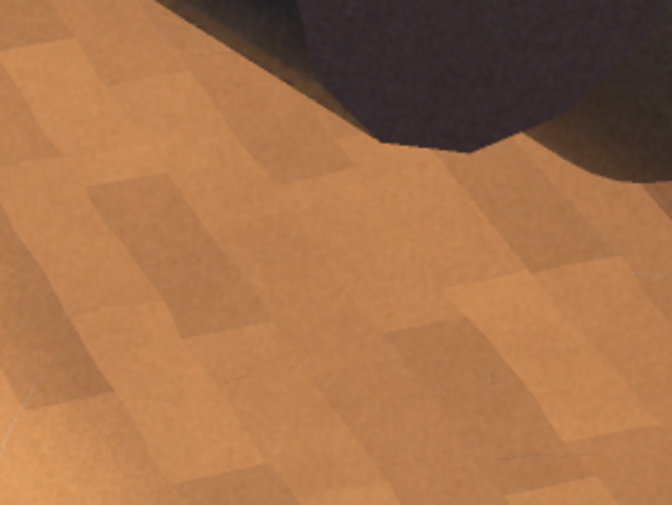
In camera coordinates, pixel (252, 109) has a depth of 123.7 cm.
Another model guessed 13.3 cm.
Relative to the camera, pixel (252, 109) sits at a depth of 123.7 cm.
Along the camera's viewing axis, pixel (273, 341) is 113.7 cm out.
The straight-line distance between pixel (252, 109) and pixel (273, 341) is 11.8 cm.
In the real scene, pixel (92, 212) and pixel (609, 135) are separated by 39.4 cm, point to point.
